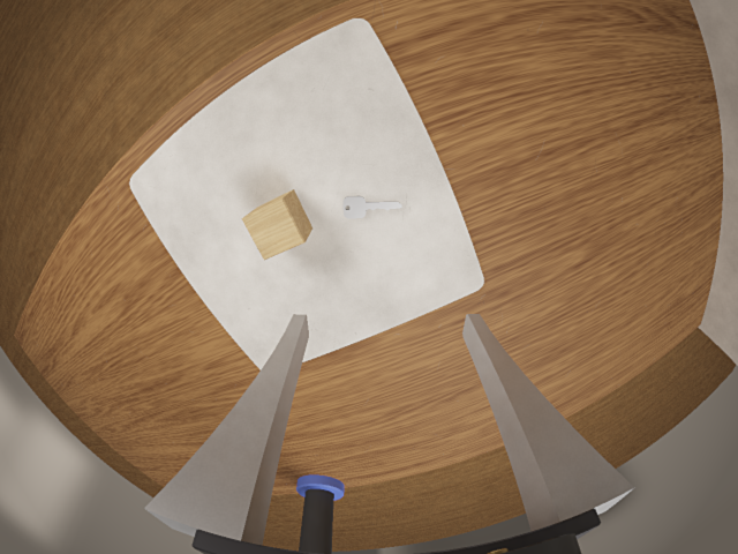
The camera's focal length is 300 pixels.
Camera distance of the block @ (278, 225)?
20.5 centimeters.
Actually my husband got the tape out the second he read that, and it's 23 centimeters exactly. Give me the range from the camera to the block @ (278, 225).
23 centimeters.
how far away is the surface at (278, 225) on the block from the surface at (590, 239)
34.1 centimeters.
